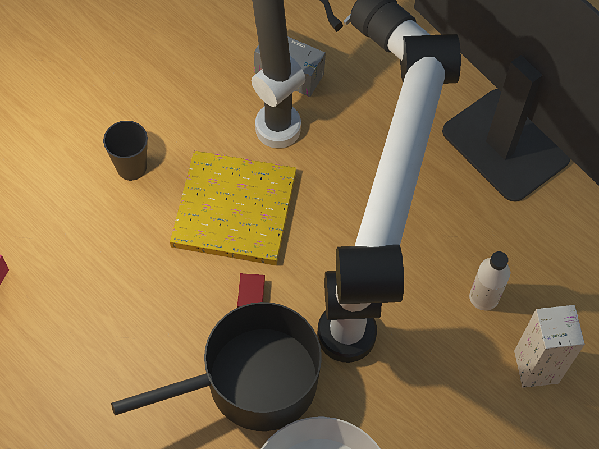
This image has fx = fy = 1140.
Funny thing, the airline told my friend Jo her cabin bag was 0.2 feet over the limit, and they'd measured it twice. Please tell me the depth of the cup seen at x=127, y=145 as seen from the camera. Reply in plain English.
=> Roughly 7.3 feet.
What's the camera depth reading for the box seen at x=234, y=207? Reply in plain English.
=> Roughly 7.2 feet from the viewpoint.
